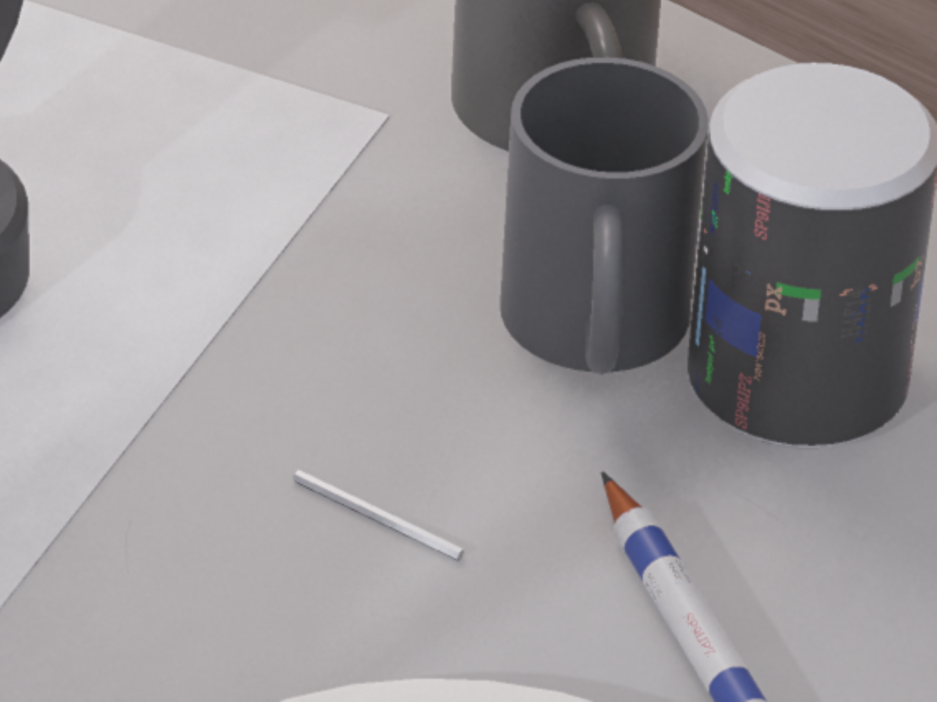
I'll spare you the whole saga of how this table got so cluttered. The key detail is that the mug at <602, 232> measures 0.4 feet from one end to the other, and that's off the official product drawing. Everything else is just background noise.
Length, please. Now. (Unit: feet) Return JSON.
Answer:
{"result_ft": 0.4}
